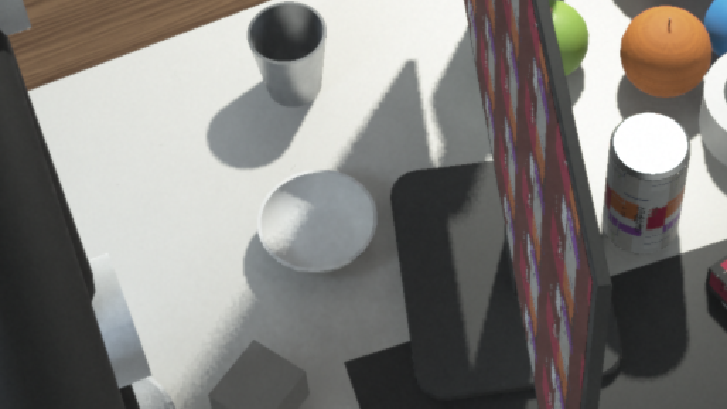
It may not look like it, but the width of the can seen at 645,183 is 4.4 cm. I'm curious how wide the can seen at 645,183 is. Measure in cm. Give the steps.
True size = 4.4 cm (from the question)
There's nothing to calculate: the width is 4.4 cm.
